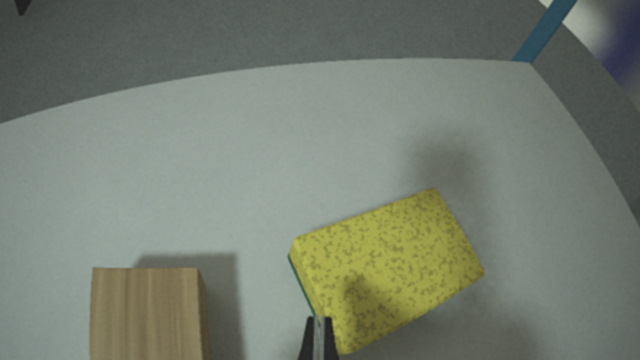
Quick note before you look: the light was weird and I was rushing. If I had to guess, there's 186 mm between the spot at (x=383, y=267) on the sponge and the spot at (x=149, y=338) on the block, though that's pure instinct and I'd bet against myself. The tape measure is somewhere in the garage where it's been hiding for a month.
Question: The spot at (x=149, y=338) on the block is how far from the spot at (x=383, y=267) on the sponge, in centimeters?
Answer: about 11.8 cm

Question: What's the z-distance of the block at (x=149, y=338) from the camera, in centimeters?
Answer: about 12 cm

